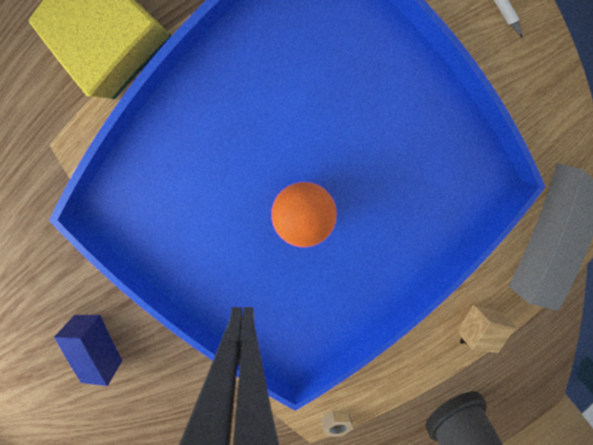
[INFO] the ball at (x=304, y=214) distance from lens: 17.7 centimeters.
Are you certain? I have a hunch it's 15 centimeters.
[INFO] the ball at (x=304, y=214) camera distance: 17.7 centimeters.
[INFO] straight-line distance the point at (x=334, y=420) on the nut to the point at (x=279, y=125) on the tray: 30.1 centimeters.
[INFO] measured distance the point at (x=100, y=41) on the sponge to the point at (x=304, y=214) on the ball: 17.5 centimeters.
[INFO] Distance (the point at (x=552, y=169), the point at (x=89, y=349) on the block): 48 centimeters.
